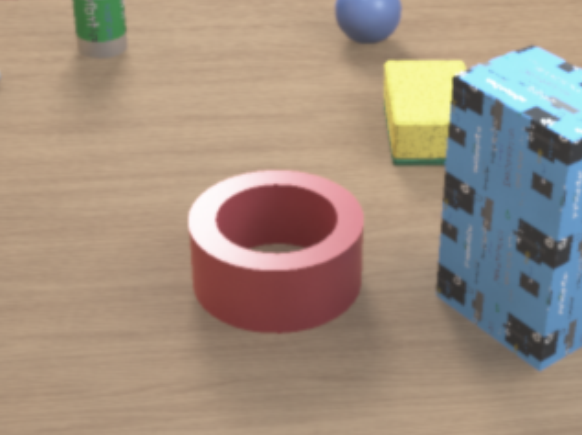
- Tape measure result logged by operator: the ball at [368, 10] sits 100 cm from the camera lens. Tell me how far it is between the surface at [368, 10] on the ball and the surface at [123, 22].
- 19.9 cm.
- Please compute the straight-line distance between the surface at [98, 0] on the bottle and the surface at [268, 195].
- 29.5 cm.
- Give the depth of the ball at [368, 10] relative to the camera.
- 100 cm.
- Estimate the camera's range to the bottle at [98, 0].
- 98.9 cm.
